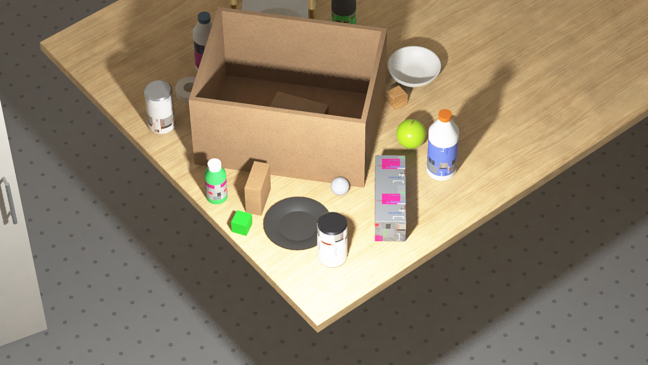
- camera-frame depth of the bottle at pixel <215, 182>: 4.11 m
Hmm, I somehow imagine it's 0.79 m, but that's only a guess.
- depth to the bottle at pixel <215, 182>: 4.11 m
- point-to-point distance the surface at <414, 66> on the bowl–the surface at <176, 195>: 0.93 m
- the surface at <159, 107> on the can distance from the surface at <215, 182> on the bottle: 0.25 m
